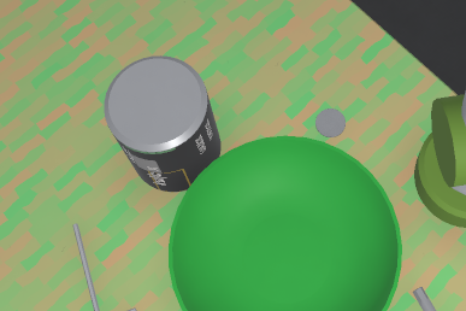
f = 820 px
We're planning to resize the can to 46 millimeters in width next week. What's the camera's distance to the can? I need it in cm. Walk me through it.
Real size ≈ 6.9 cm
Opposite edges: (123, 149), (207, 96)
Size in the image = √((207 − 123)² + (149 − 96)²) = 99 px
Depth = focal length × real size ÷ size in the image = 820 × 6.9 ÷ 99 = 57.2 cm
